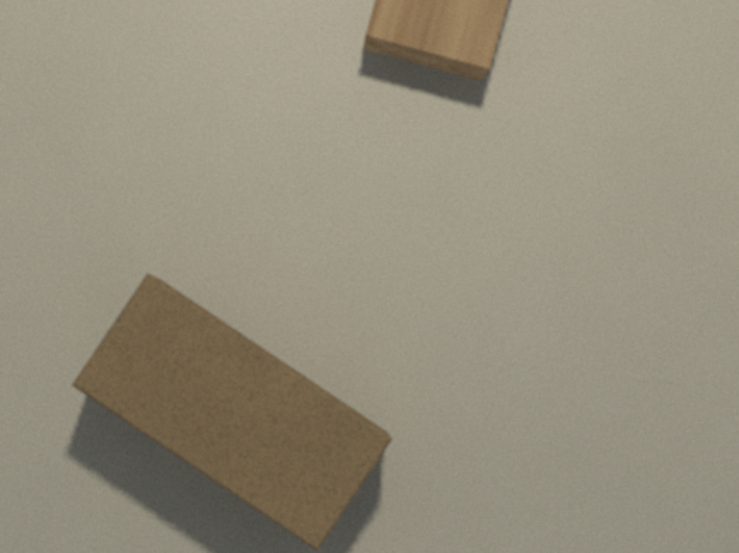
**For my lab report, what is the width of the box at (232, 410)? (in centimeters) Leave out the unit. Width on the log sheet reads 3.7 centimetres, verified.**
3.7

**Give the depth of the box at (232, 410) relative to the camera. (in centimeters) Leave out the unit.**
38.1

